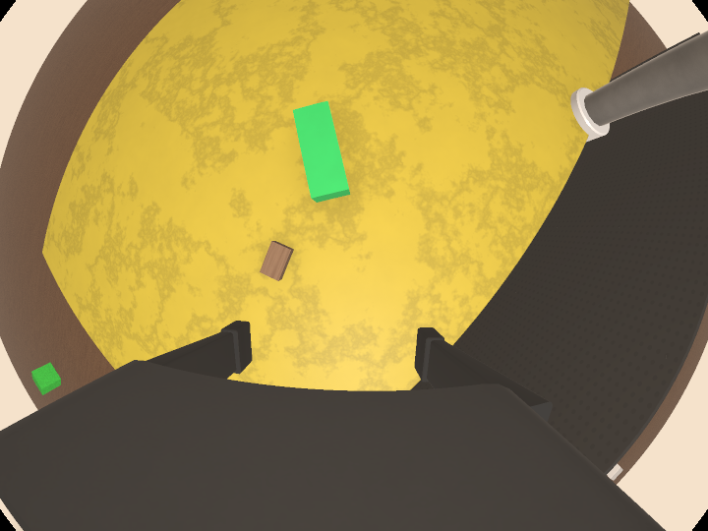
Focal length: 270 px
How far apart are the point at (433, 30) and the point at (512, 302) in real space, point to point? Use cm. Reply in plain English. About 68 centimetres apart.
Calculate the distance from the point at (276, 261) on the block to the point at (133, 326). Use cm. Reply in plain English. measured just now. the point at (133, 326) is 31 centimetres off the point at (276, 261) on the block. Based on your figure, 31 centimetres.
